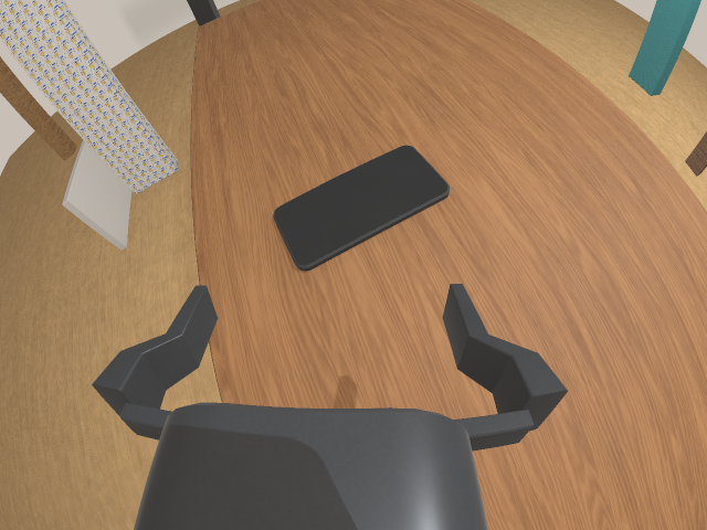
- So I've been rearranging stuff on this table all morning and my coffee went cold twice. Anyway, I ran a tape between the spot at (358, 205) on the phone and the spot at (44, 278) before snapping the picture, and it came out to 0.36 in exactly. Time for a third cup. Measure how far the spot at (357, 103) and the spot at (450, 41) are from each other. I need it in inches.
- ~8.2 in
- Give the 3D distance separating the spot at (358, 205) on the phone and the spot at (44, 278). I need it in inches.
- That 0.36 in doesn't fit this picture. I'd estimate 94.5 in.
